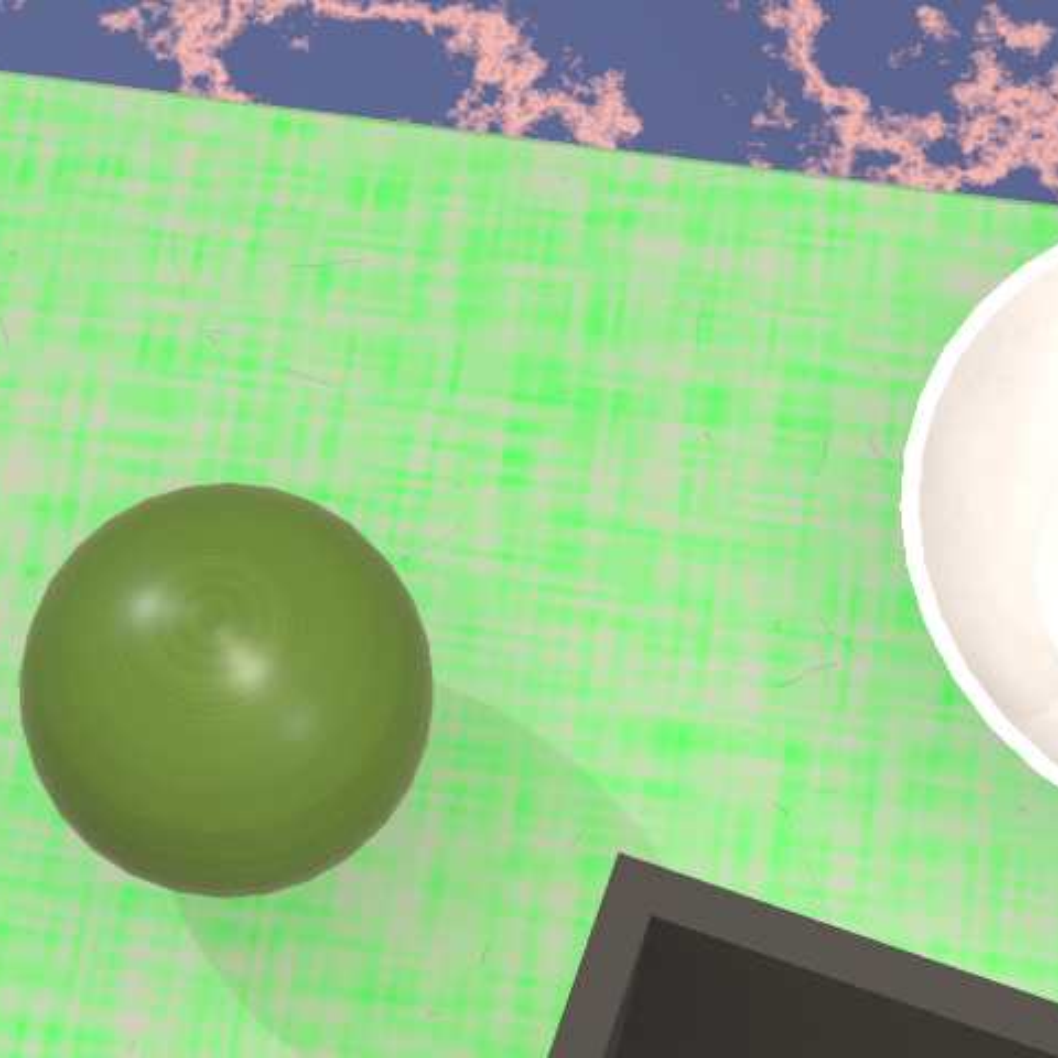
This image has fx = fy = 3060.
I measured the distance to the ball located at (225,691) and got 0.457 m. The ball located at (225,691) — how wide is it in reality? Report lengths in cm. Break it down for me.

Depth = 45.7 cm, as given
Opposite edges: (79, 544), (372, 837)
Apparent span = √((372 - 79)² + (837 - 544)²) = 414 px
True span = depth × apparent span / focal length = 45.7 × 414 / 3060 = 6.2 cm
